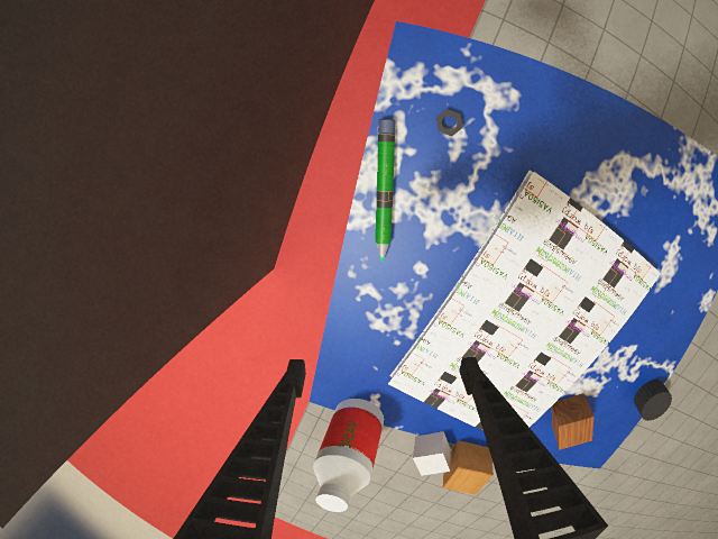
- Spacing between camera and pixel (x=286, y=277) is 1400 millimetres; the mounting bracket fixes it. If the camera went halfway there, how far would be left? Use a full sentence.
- That would be 700 millimetres.
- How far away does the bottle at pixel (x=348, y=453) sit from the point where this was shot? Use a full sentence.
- The scene depth at the bottle at pixel (x=348, y=453) is 318 millimetres.
